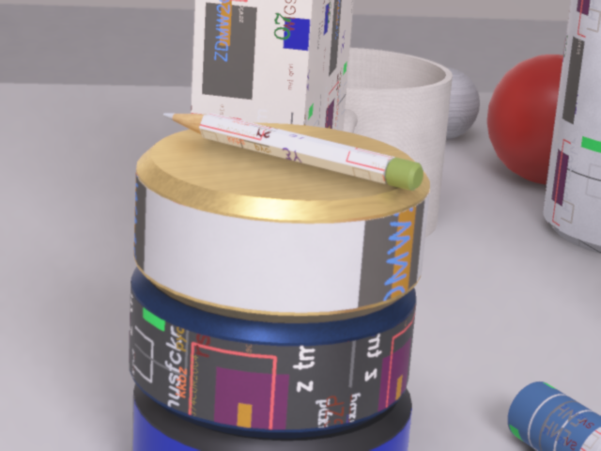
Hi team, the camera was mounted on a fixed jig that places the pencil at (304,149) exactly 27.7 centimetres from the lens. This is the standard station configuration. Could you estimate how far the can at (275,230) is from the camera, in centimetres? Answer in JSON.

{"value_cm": 25.6}

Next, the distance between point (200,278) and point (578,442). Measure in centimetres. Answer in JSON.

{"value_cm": 10.3}

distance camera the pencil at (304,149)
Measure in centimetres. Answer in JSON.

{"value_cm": 27.7}

